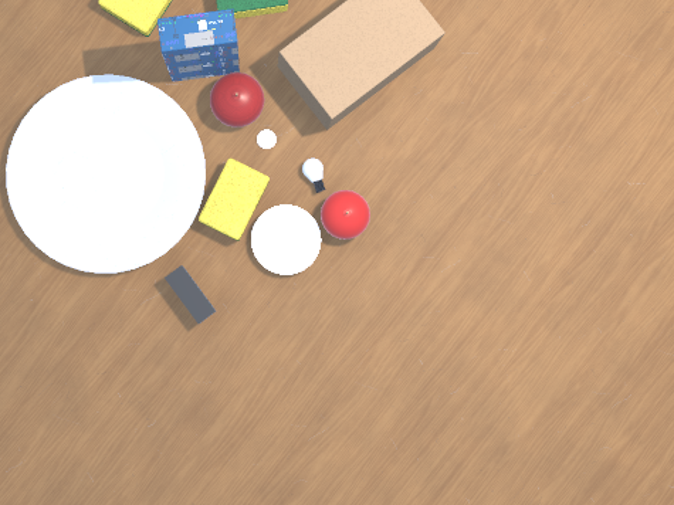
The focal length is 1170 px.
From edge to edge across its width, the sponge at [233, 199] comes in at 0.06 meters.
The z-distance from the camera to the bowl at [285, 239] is 1.57 meters.
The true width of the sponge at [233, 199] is 0.06 meters.
